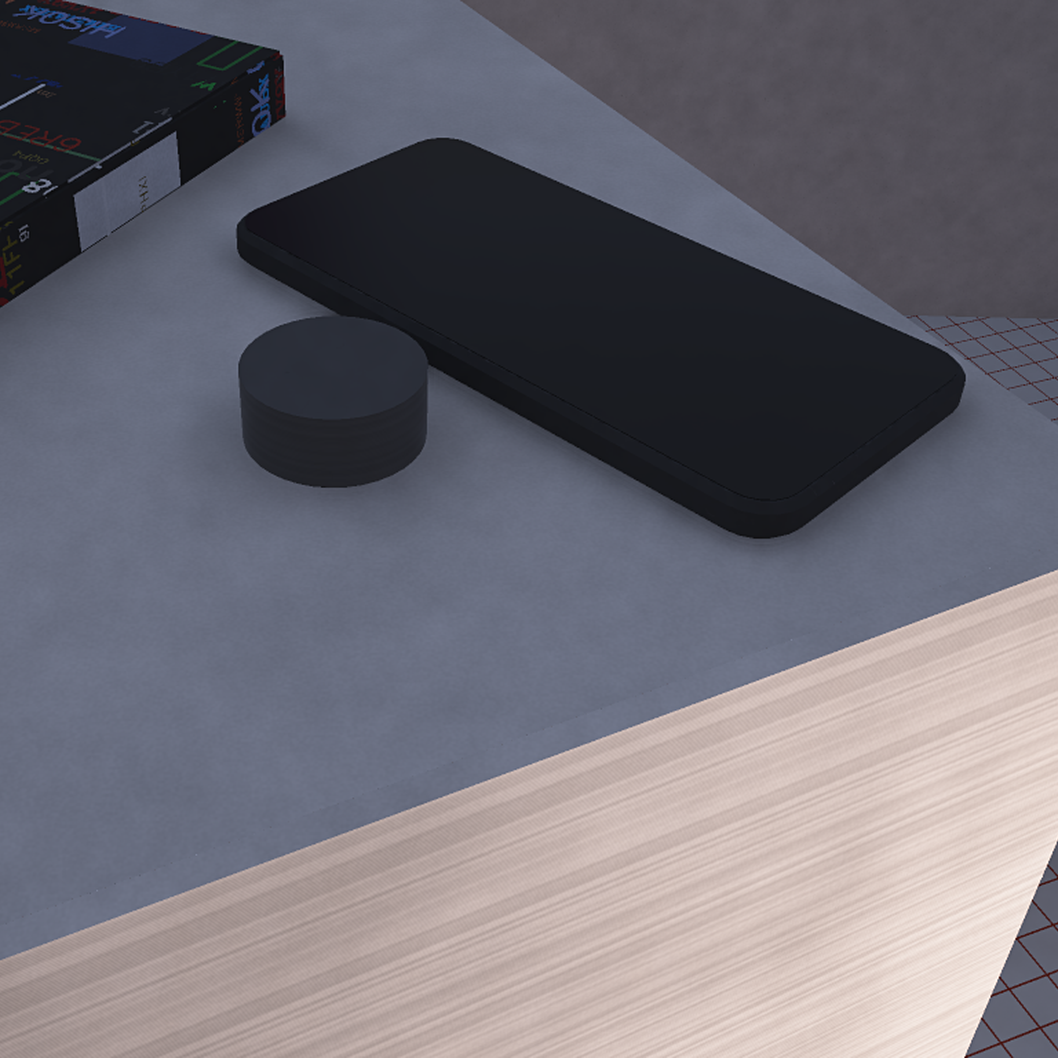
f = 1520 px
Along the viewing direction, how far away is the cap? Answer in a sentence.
The depth is 10.6in.

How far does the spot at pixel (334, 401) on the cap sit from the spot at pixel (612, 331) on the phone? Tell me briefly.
Close to 2.6in.

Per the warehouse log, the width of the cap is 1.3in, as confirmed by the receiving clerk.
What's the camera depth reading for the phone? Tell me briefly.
11.8in.

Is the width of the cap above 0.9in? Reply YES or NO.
YES

